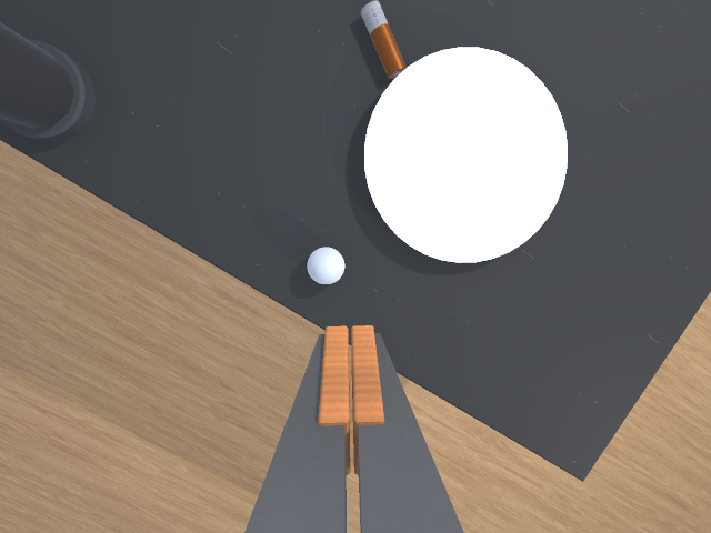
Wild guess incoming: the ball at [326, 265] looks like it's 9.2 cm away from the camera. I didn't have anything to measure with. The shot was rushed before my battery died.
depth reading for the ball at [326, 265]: 37.7 cm
